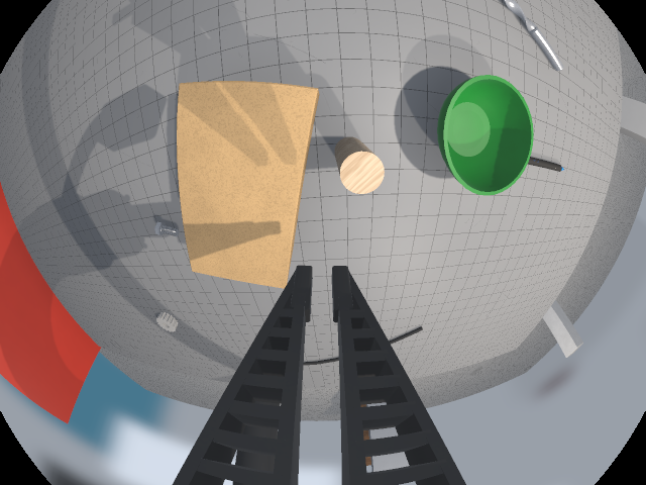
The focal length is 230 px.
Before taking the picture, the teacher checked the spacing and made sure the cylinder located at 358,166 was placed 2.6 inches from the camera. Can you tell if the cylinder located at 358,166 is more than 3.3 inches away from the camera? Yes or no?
no

